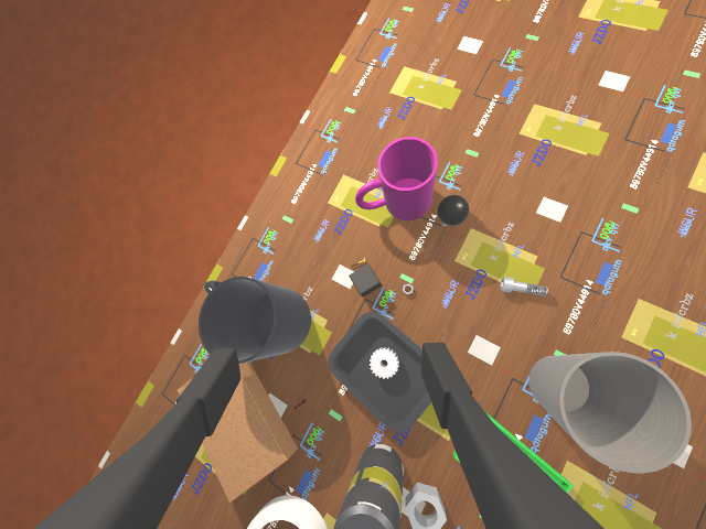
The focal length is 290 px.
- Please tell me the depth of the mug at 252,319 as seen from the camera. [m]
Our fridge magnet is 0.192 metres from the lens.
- 0.421 metres
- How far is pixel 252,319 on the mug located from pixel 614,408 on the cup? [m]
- 0.429 metres
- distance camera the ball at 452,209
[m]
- 0.361 metres
